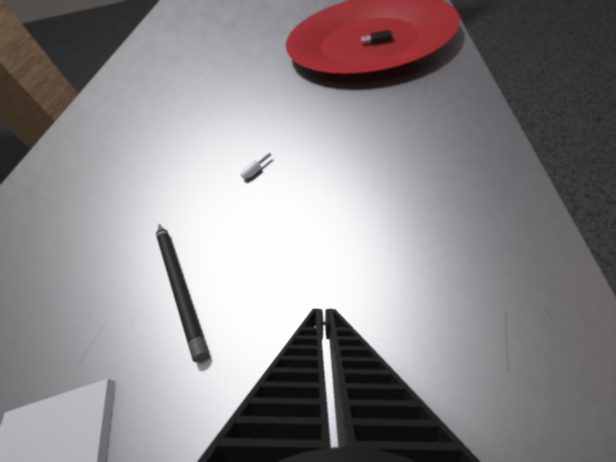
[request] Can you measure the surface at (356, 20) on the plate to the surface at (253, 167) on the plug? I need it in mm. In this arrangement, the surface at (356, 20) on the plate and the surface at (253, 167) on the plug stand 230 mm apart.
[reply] 230
